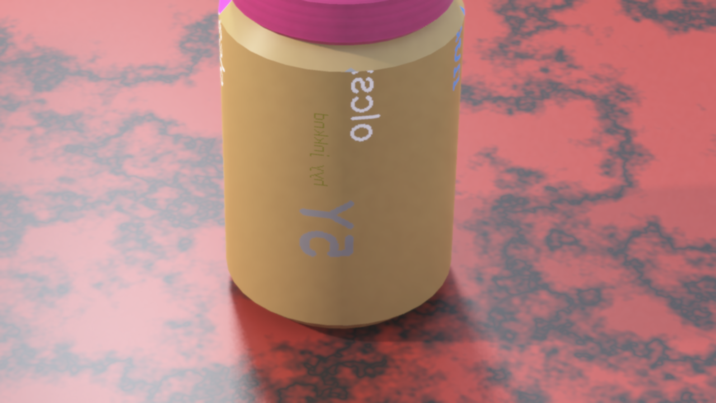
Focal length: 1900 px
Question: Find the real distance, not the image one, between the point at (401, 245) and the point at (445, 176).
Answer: 2.3cm

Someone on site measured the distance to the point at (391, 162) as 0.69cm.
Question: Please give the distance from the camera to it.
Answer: Roughly 49.9cm. The 0.69cm figure must have the wrong number or unit.

